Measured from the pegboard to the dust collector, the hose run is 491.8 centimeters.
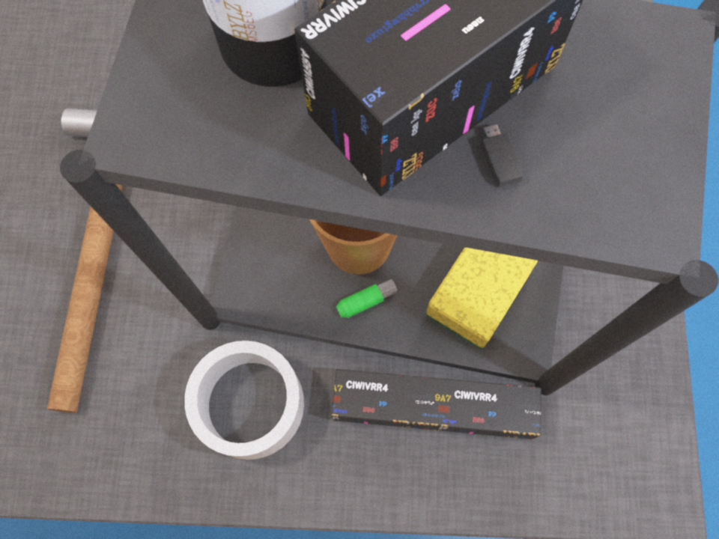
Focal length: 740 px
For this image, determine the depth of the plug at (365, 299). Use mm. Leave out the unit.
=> 664
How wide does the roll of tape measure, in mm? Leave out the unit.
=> 101
